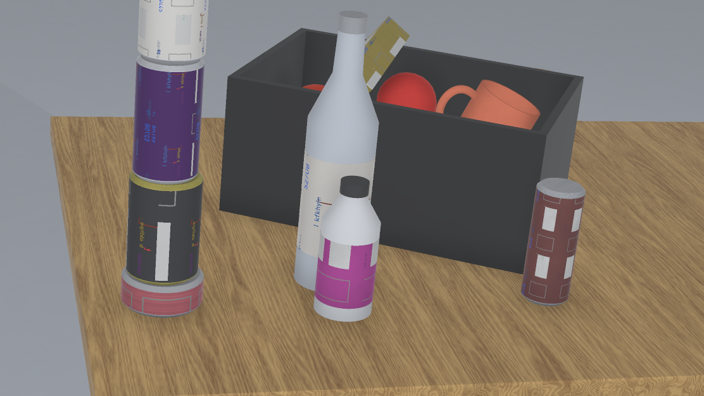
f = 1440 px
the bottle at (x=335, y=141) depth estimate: 150 centimeters
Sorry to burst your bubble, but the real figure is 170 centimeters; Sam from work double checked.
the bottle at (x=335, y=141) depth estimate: 170 centimeters
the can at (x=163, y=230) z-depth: 163 centimeters
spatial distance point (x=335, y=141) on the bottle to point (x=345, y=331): 22 centimeters
